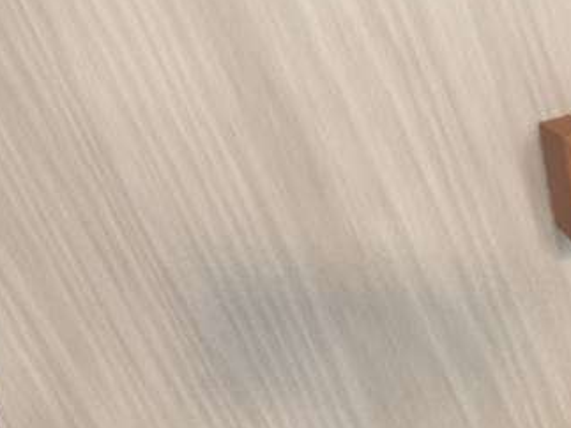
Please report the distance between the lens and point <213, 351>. approximately 19.5 cm
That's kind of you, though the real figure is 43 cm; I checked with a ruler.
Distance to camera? 43 cm
